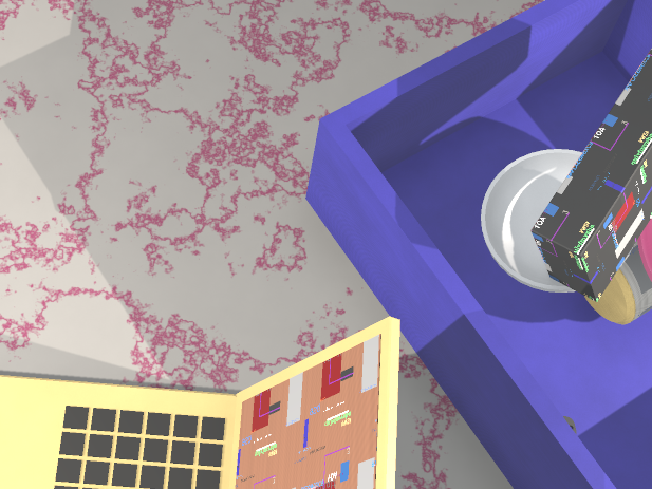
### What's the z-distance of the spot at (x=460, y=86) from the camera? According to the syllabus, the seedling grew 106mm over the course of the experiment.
Around 1021mm.

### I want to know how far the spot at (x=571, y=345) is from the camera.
About 1027mm from the camera.

